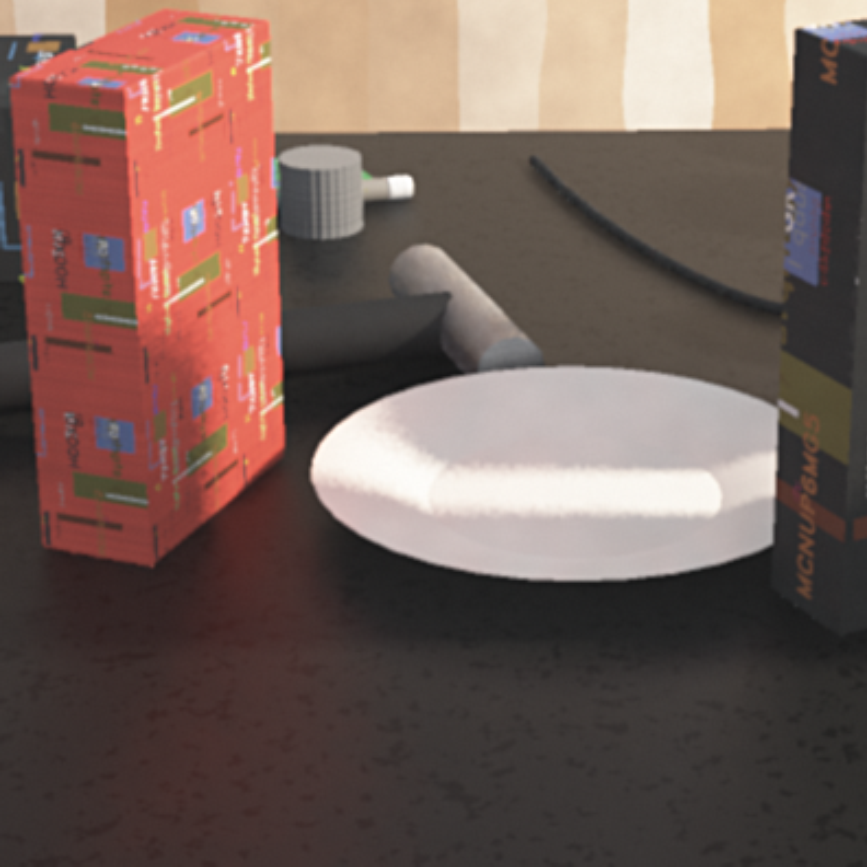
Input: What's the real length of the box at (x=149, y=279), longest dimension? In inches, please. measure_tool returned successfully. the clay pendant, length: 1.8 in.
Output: 6.8
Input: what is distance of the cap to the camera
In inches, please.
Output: 43.8
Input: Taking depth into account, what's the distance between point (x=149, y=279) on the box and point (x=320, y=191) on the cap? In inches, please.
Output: 12.8
